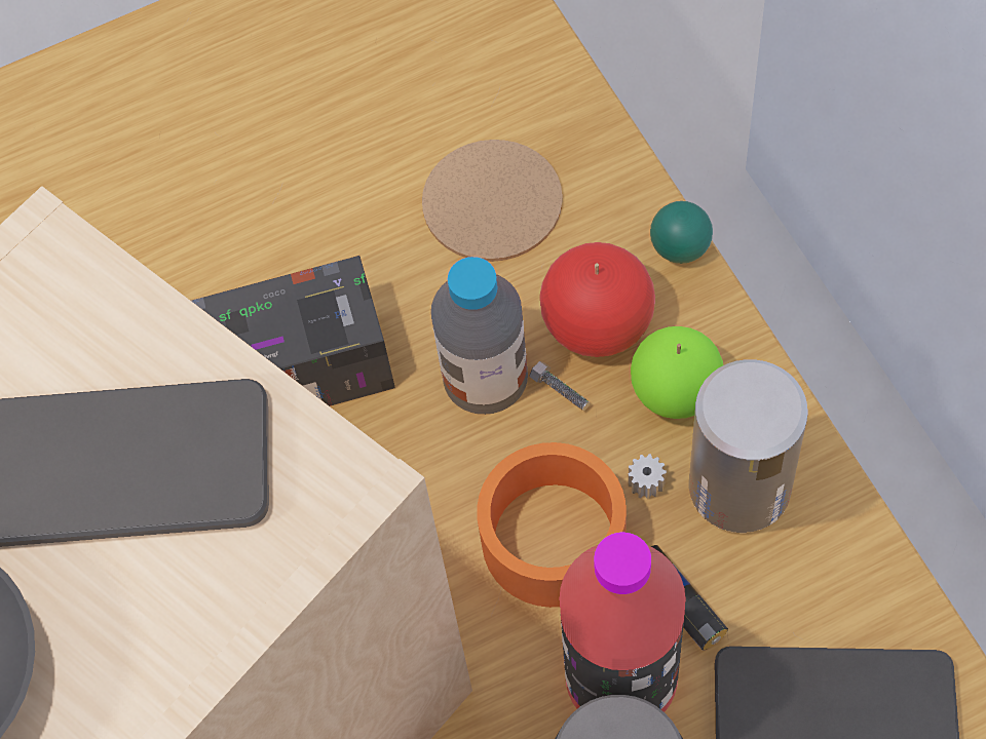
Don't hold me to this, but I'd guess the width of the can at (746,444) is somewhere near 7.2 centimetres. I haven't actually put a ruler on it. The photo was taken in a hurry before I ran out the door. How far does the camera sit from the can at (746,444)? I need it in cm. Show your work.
Real size ≈ 6.4 cm
Edges: (692, 440), (800, 452)
Apparent size = √((800 - 692)² + (452 - 440)²) = 109 px
Focal length ≈ 1860 px
Depth = focal length × real size / apparent size = 1860 × 6.4 / 109 = 109.2 cm
